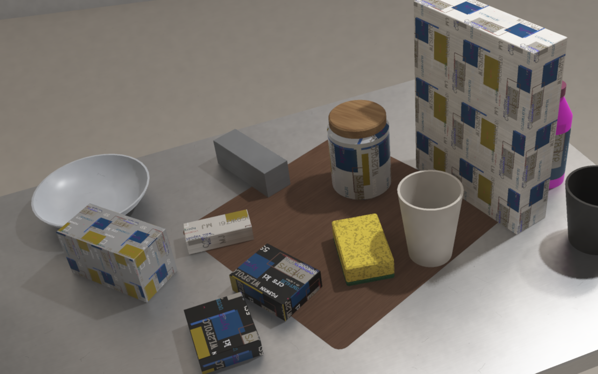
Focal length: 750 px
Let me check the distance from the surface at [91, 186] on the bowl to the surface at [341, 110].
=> 414 millimetres
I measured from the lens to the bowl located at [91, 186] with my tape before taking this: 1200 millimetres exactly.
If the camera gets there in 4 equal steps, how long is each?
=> 300 millimetres
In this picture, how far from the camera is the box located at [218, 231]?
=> 1047 millimetres
